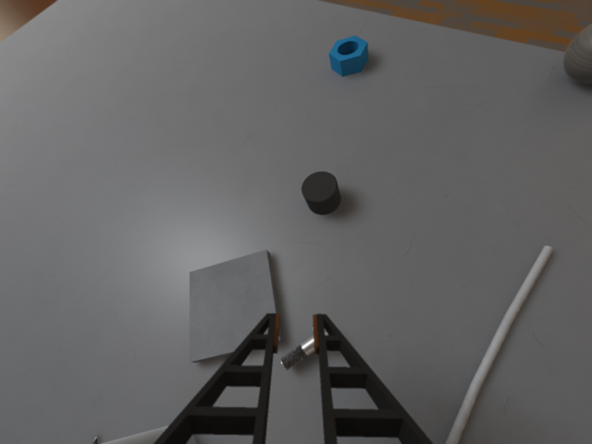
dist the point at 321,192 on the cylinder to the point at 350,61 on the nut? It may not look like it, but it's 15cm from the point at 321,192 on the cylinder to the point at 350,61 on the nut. It comes to 15cm.
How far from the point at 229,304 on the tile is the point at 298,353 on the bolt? 6cm
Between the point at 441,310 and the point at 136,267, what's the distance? Straight line: 23.9cm.
